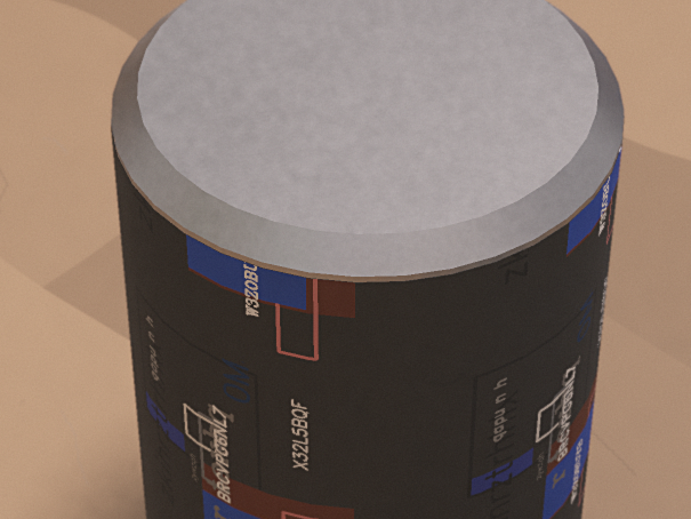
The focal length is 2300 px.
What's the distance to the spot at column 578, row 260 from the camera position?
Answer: 323 mm
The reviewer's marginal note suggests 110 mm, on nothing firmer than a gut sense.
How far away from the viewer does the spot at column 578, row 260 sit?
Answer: 323 mm
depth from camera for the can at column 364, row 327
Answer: 311 mm
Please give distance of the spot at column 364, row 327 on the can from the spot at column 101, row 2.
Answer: 236 mm
